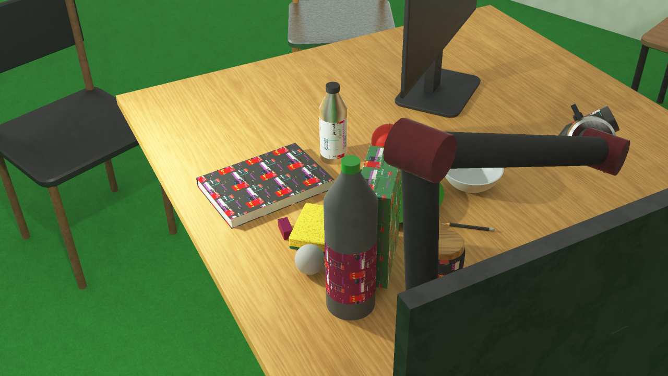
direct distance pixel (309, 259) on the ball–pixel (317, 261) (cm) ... 1.4
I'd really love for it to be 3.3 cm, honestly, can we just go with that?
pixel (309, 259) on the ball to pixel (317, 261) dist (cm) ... 1.4
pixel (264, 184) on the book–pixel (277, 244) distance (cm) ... 16.8
